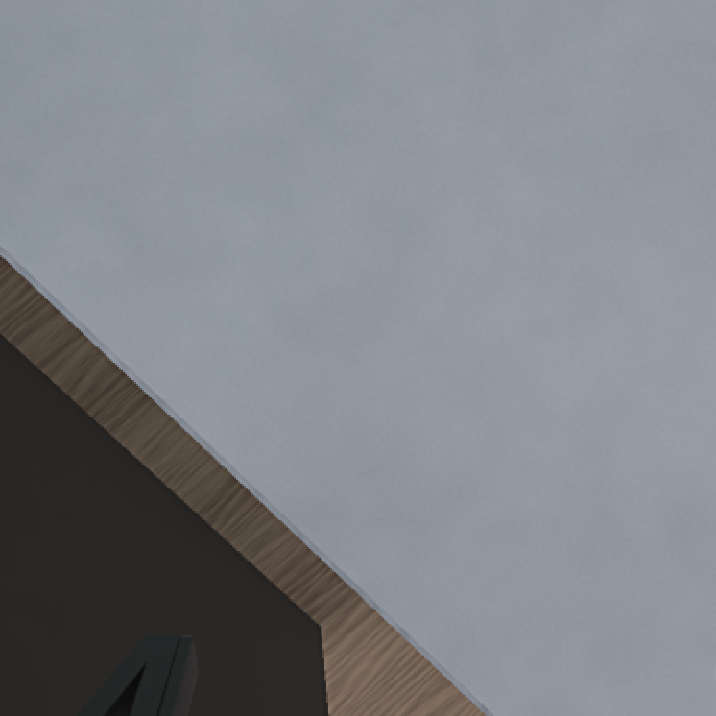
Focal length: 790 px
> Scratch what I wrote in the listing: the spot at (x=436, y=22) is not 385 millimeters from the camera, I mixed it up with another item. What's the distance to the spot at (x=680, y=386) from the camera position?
171 millimeters
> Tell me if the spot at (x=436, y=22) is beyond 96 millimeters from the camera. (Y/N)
Y
